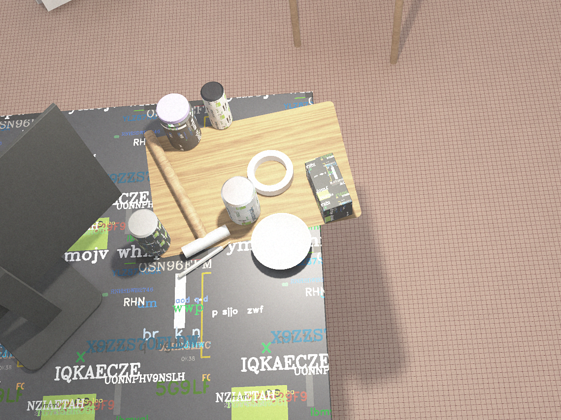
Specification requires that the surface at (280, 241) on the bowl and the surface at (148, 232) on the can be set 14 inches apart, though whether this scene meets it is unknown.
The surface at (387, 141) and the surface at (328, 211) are 43 inches apart.
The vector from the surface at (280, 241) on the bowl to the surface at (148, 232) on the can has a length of 11 inches.
